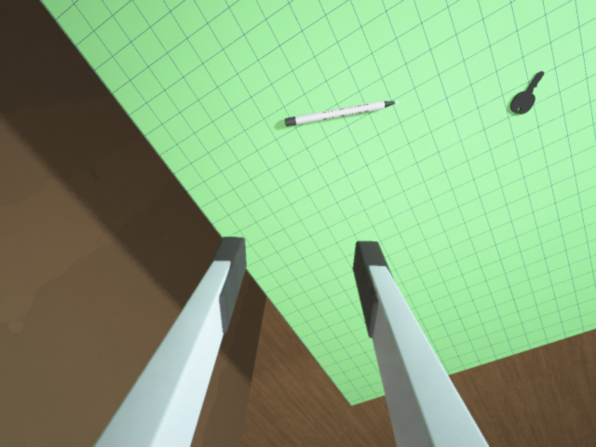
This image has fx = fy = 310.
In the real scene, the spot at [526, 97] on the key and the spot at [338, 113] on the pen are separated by 21.8 cm, point to point.
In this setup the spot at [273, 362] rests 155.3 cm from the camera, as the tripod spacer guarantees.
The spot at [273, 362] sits 155.3 cm from the camera.
